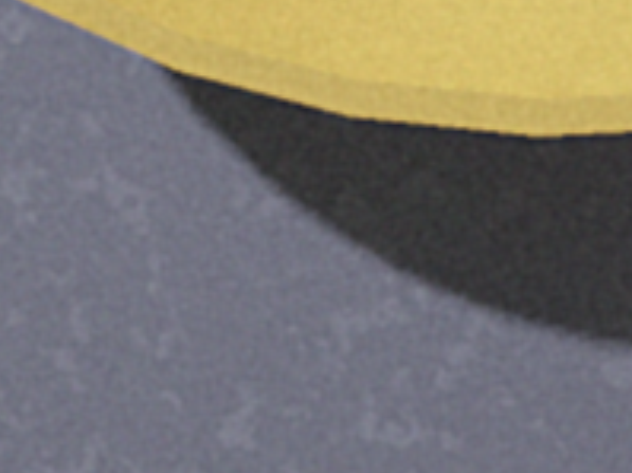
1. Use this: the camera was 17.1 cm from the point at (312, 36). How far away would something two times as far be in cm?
34.2 cm.
